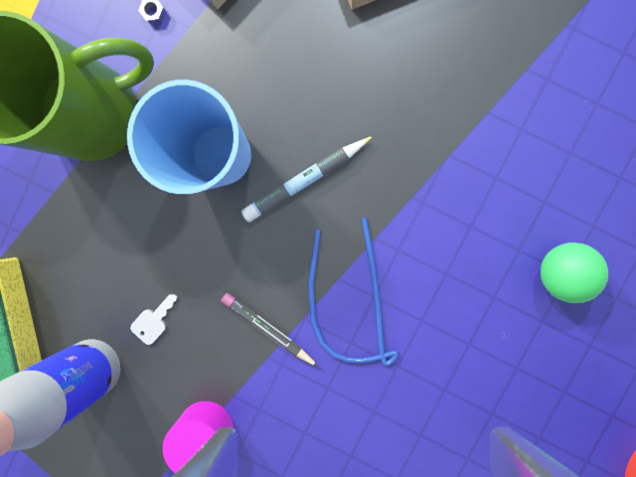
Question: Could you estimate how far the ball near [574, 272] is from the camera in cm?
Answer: I'd estimate 33.2 cm.

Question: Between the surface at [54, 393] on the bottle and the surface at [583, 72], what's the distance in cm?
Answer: Roughly 42.6 cm.

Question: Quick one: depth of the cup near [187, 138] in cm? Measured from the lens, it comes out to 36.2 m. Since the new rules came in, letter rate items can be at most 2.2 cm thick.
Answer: Roughly 36.2 cm. The 36.2 m figure must have the wrong number or unit.

